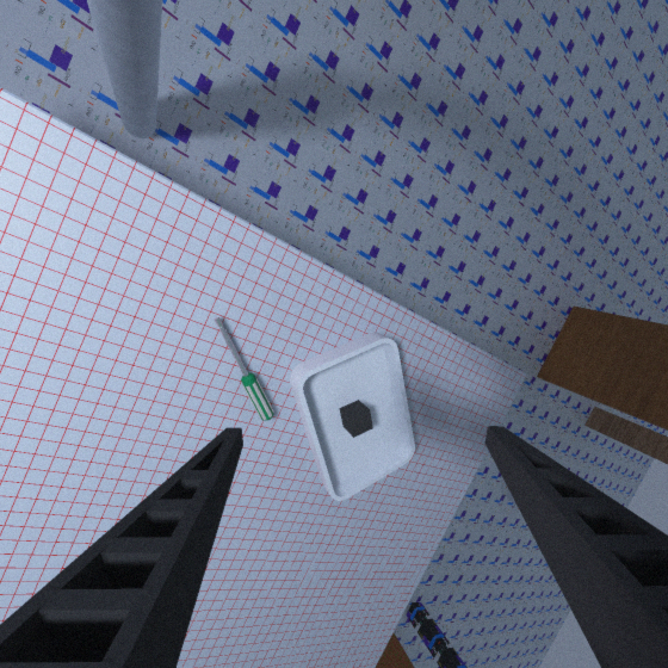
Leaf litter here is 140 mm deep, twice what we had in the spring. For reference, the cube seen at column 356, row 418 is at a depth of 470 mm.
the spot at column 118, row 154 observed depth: 316 mm
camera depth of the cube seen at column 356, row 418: 470 mm
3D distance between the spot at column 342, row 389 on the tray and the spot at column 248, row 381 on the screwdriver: 135 mm
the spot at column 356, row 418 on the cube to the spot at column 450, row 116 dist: 1544 mm
